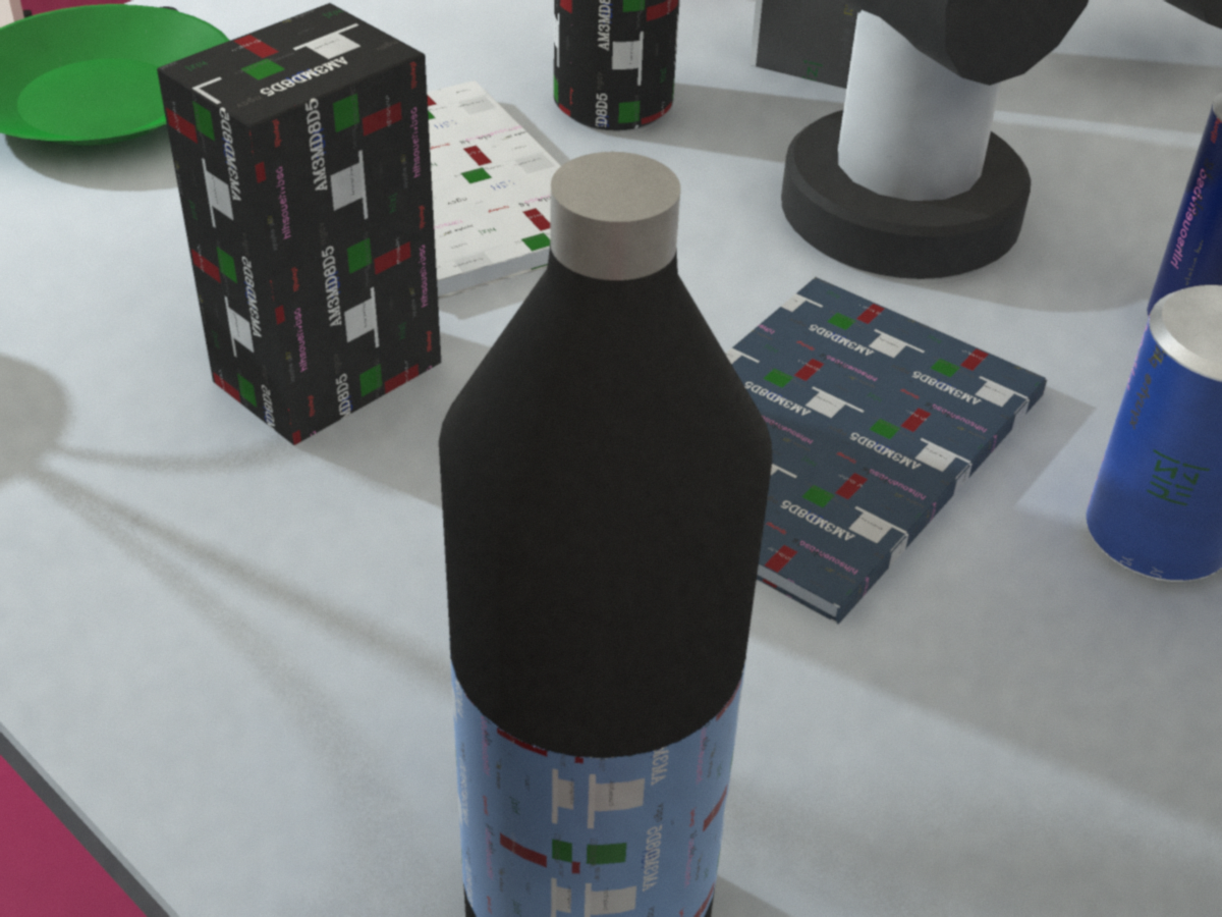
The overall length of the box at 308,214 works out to 18.7 centimetres.
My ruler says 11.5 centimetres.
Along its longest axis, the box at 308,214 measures 11.5 centimetres.
